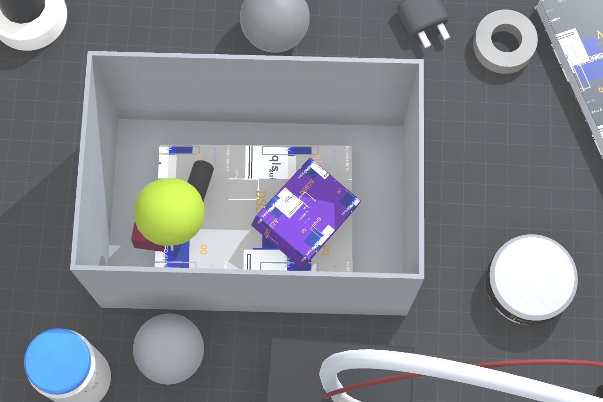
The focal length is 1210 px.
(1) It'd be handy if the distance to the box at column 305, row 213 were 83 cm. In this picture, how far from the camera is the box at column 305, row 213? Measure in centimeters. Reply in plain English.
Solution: It's about 115.5 cm away.
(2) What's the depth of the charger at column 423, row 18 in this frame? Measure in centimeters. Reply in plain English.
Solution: Roughly 124.5 cm from the viewpoint.
